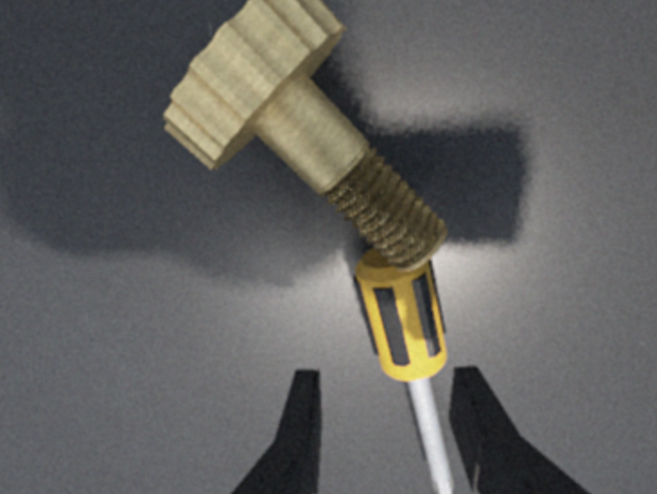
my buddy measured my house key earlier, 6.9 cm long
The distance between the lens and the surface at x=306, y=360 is 15.4 cm.
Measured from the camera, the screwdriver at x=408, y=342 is 11.9 cm away.
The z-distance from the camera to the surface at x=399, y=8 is 10.5 cm.
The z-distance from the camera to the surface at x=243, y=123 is 7.4 cm.
